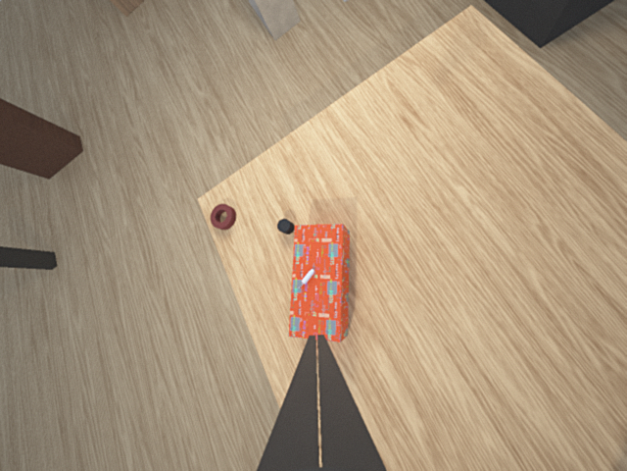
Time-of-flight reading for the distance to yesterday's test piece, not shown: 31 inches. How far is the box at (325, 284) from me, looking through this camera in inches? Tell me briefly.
About 18.3 inches.
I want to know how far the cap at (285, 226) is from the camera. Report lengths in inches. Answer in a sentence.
It's about 22 inches away.
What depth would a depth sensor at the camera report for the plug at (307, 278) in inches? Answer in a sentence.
It's about 18.5 inches away.
